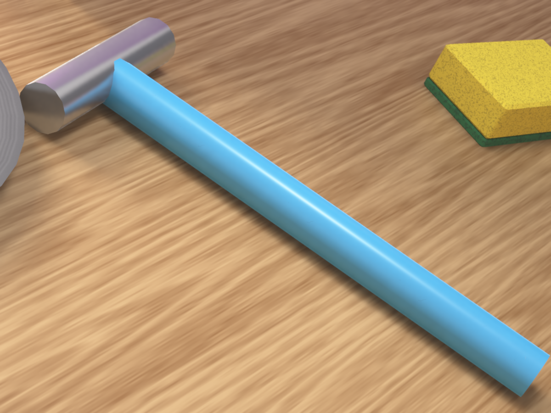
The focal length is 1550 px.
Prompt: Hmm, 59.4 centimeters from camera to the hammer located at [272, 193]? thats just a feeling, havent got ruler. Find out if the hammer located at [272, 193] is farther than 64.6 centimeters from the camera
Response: yes

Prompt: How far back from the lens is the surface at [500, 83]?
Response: 93.3 centimeters

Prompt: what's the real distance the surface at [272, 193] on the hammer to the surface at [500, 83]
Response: 22.3 centimeters

